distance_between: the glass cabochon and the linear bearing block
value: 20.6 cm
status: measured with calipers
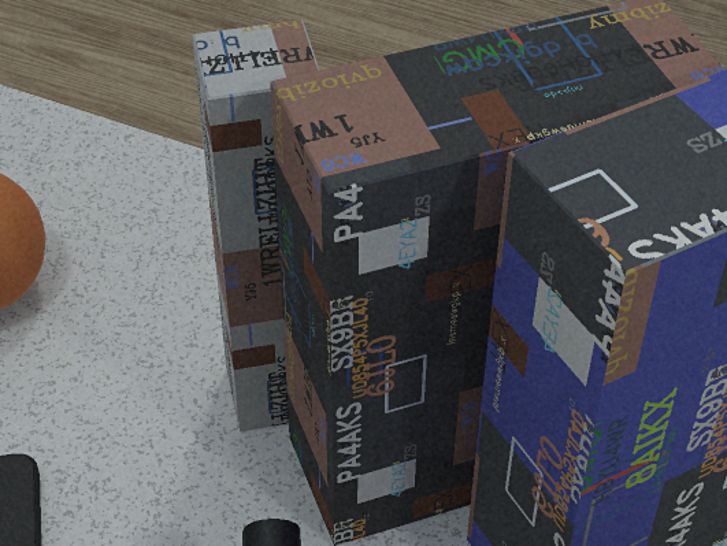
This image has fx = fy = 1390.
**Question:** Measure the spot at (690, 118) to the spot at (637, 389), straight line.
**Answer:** 8.9 cm.

